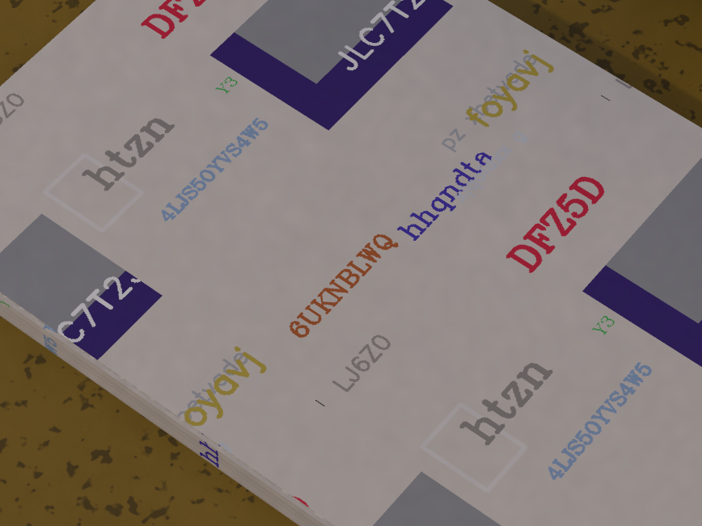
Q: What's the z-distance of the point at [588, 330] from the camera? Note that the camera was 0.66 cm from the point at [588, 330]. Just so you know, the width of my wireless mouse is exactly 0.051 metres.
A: I think there's been a mix-up: it looks like 0.659 metres, not 0.66 cm.
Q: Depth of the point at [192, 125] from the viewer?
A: ~0.694 metres
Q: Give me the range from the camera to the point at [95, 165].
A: ~0.686 metres
